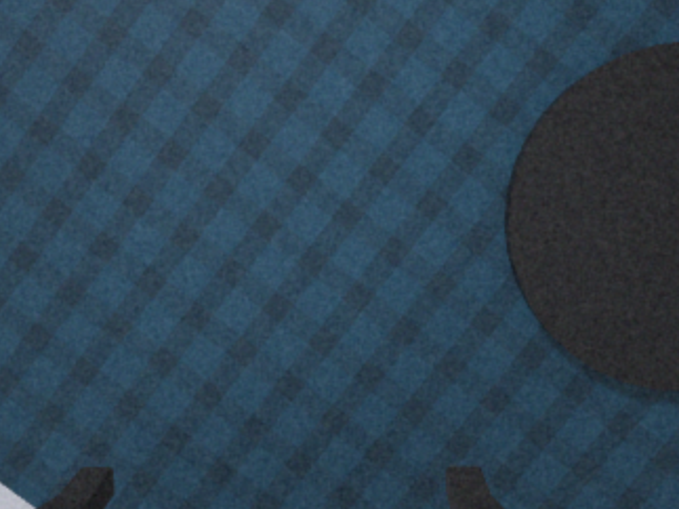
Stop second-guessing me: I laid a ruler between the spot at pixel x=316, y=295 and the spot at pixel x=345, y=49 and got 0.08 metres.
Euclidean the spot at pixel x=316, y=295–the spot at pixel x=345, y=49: 0.08 metres
